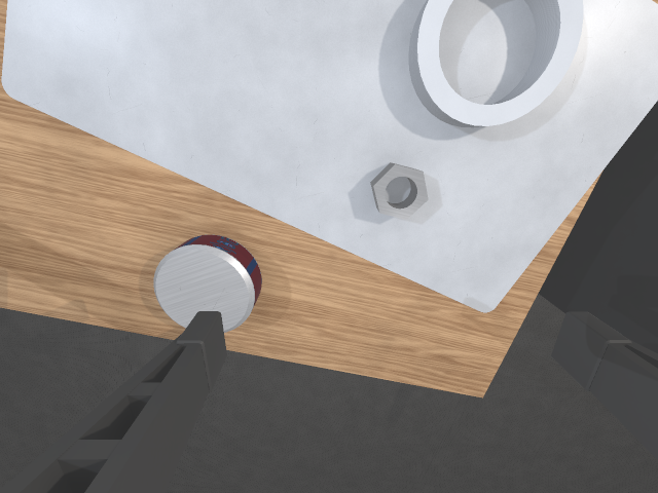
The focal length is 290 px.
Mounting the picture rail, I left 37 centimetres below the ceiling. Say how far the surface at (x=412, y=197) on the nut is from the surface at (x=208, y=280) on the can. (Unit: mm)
179 mm
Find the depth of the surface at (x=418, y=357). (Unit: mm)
305 mm
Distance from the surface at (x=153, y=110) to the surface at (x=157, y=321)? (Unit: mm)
197 mm
